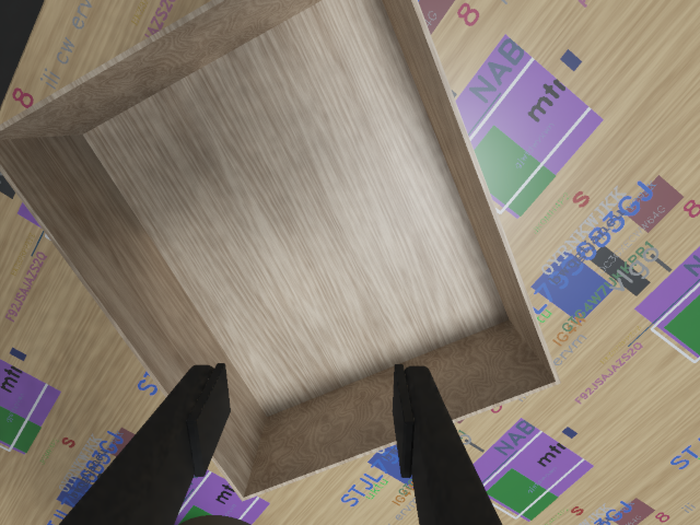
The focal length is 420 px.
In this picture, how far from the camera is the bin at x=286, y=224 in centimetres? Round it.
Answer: 25
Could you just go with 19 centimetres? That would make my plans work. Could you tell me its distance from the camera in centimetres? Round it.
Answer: 25
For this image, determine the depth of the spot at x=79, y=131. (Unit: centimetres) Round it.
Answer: 22
